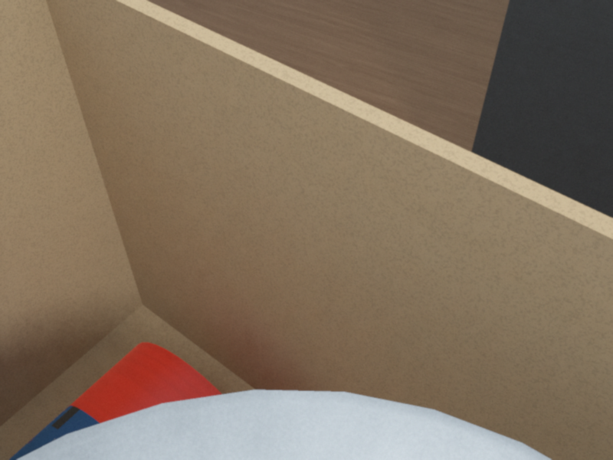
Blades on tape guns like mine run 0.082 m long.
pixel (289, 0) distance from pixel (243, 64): 2.406 m
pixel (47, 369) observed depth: 0.358 m
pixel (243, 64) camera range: 0.198 m
